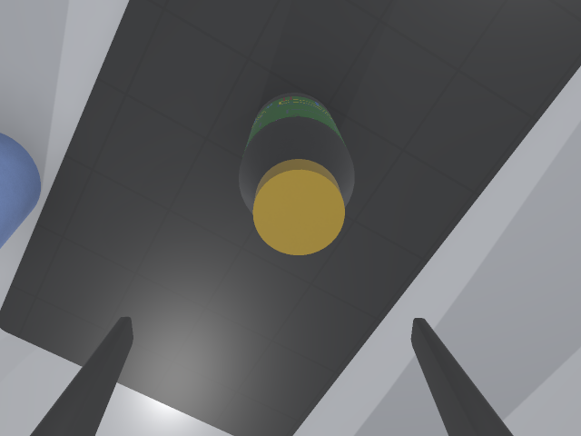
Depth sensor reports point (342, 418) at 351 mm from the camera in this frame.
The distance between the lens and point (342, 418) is 351 mm.
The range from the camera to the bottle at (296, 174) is 155 mm.
